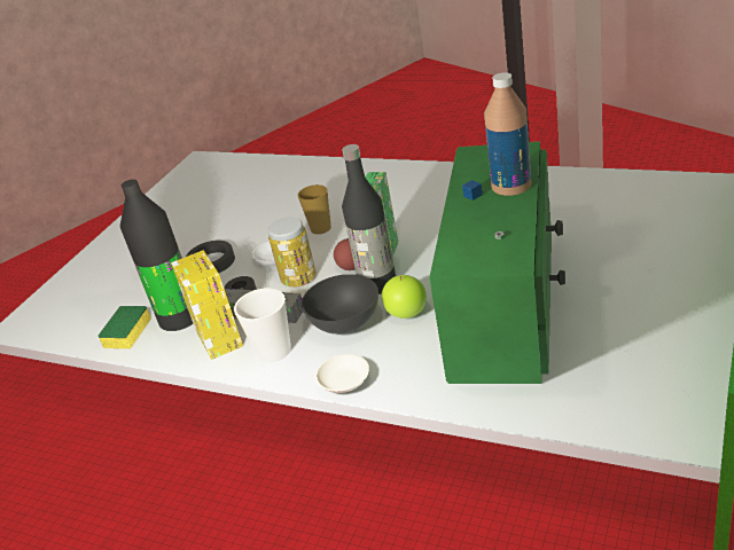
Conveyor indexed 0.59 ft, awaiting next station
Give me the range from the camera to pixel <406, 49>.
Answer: approx. 16.8 ft
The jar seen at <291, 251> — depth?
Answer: approx. 5.5 ft
